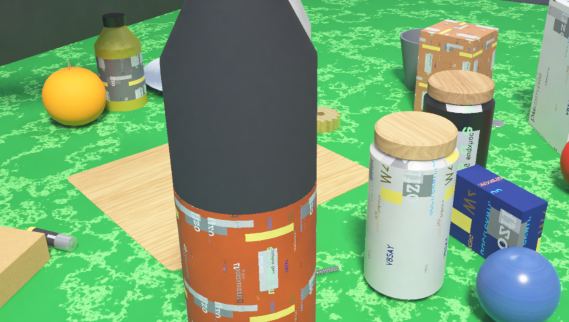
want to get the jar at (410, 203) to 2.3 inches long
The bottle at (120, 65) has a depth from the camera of 33.9 inches.
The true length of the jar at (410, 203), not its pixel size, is 6 inches.
